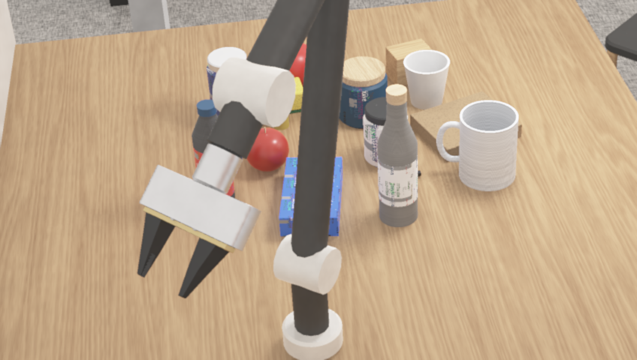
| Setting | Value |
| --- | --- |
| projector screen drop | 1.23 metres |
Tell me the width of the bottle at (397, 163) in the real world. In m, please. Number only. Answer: 0.06
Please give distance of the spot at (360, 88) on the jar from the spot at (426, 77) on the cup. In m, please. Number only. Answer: 0.12
